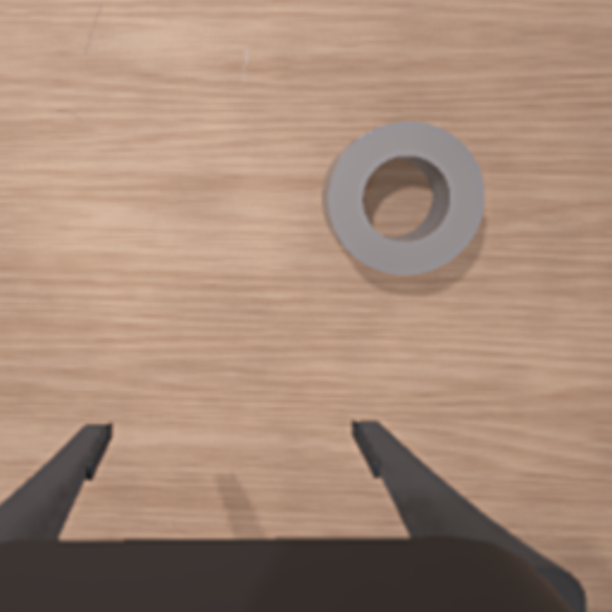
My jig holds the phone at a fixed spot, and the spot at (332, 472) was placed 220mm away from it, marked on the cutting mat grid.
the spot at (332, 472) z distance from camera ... 220mm
